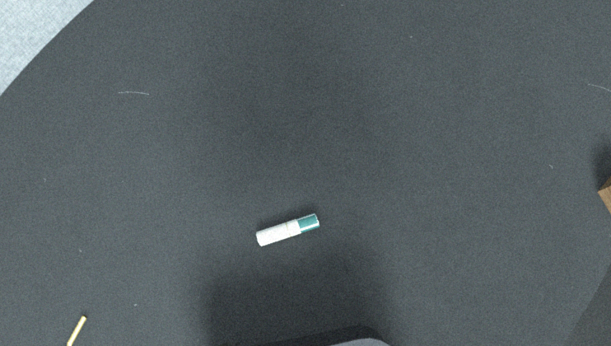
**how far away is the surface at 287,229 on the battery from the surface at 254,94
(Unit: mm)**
117 mm

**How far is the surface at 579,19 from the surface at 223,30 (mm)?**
387 mm

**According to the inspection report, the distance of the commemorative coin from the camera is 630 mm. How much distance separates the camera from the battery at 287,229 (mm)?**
249 mm

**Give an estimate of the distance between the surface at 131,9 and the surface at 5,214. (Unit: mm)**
258 mm

